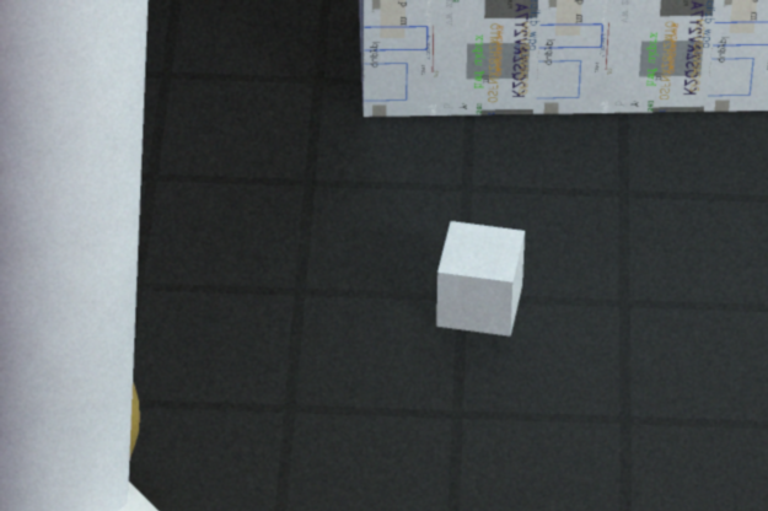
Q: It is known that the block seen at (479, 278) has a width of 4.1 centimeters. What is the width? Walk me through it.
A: Real size ≈ 4.1 cm (your figure)
So the width is 4.1 cm.
